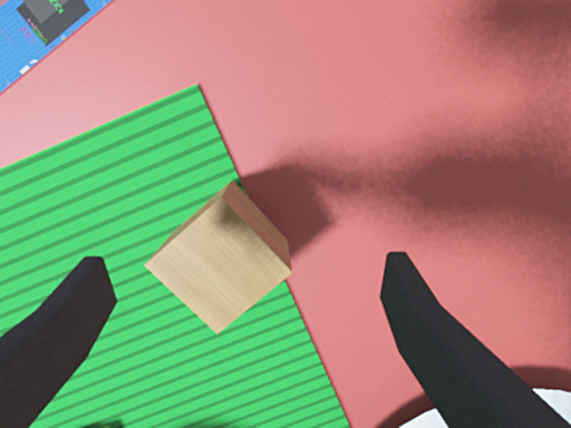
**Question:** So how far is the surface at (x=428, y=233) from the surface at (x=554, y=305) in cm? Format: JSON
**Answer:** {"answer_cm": 9.4}

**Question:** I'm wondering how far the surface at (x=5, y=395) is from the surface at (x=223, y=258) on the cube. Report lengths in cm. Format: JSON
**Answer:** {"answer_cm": 8.9}

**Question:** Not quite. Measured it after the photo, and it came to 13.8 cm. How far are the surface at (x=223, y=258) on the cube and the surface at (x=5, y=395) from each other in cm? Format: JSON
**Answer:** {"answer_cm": 13.8}

